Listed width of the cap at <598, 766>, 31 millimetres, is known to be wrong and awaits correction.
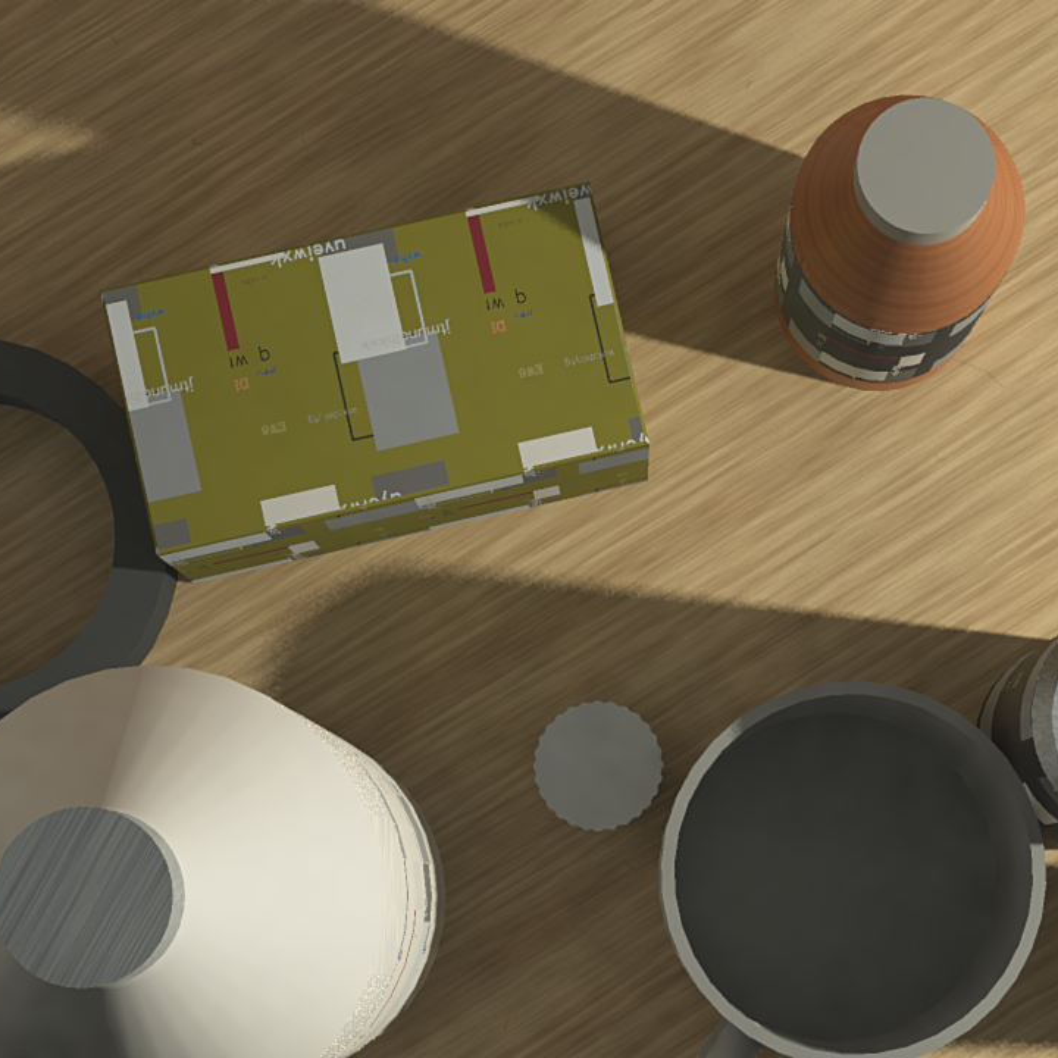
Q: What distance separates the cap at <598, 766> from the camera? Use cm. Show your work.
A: True span ≈ 3.1 cm
Opposite edges: (537, 773), (660, 759)
Apparent span = √((660 − 537)² + (773 − 759)²) = 124 px
Focal length ≈ 3470 px
Distance = focal length × true span ÷ apparent span = 3470 × 3.1 ÷ 124 = 86.8 cm
